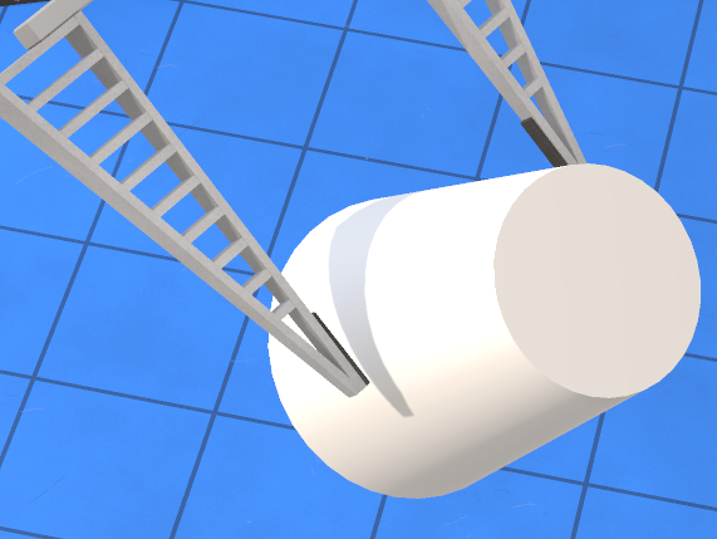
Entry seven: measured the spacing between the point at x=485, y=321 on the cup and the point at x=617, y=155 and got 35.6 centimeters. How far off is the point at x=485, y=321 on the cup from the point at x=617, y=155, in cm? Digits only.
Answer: 35.6
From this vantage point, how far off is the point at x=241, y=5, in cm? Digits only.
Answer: 114.8
